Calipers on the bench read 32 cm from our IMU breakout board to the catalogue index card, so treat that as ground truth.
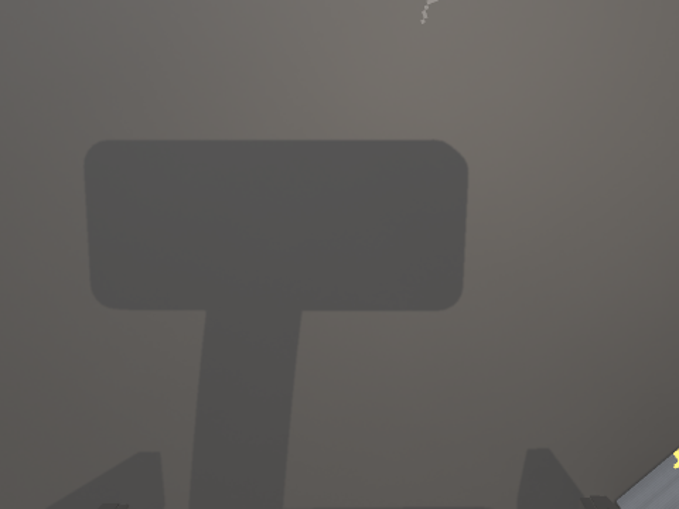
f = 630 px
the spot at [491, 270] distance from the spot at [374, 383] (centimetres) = 3
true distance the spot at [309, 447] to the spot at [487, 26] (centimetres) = 9
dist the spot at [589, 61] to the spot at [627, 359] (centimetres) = 6
